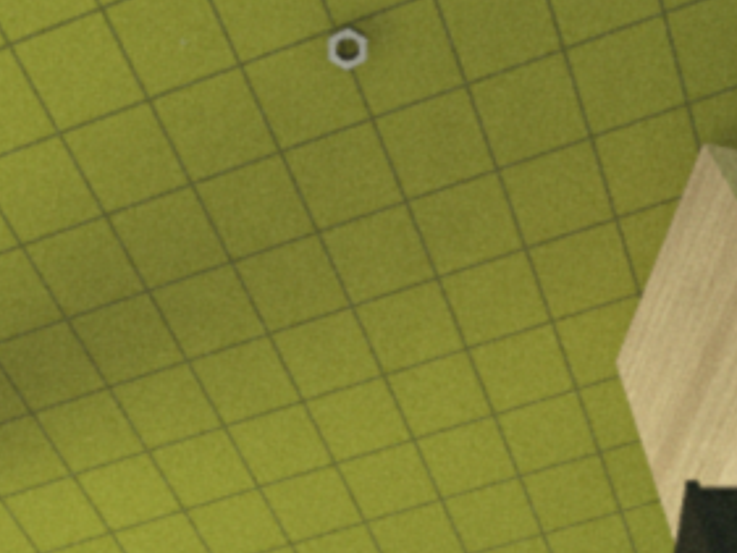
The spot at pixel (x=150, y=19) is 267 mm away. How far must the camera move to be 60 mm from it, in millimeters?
207 mm
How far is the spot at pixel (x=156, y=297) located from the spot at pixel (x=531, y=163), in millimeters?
97 mm
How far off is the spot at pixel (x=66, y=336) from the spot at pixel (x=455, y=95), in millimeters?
115 mm
